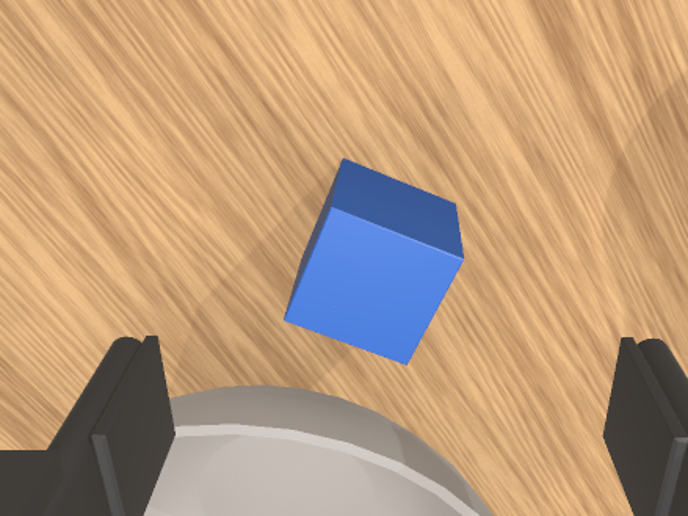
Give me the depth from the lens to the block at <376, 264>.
157 millimetres

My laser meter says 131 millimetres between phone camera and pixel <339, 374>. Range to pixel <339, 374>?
131 millimetres

